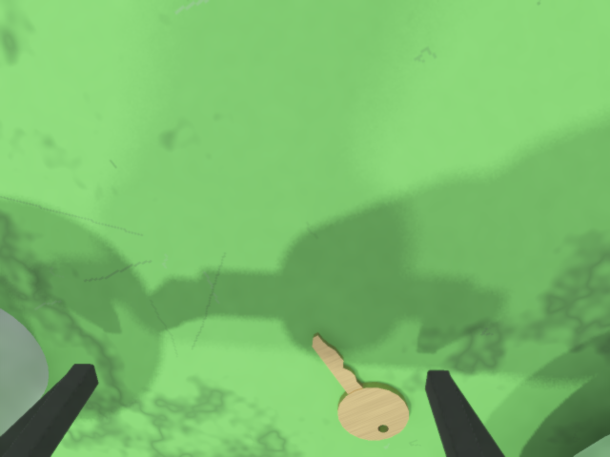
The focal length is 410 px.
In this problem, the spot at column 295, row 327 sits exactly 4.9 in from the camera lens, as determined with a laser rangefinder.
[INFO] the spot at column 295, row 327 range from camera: 4.9 in
